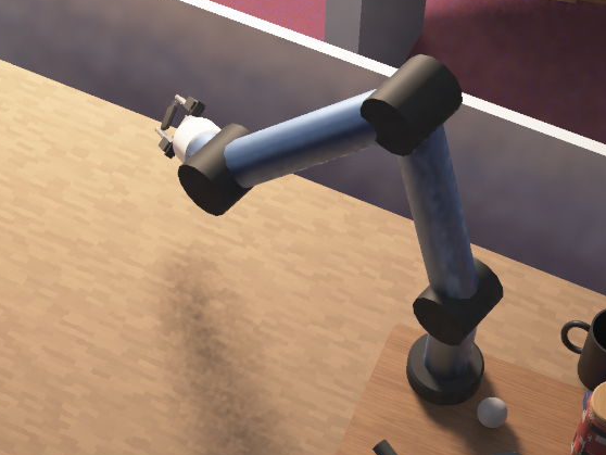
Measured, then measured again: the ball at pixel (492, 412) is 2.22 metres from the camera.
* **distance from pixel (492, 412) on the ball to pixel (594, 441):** 0.17 metres.
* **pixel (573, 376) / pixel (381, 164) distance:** 0.59 metres.
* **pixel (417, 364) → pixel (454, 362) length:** 0.08 metres.
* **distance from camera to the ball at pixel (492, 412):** 2.22 metres.
